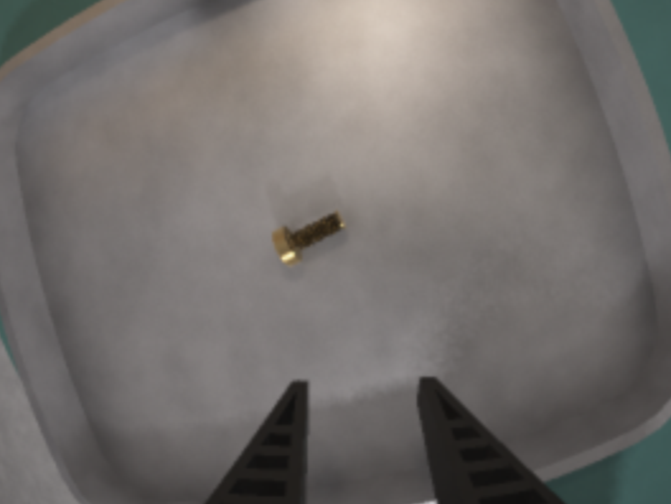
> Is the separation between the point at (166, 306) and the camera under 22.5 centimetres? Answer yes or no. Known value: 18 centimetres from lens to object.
yes
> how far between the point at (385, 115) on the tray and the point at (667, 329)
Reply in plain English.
14 centimetres
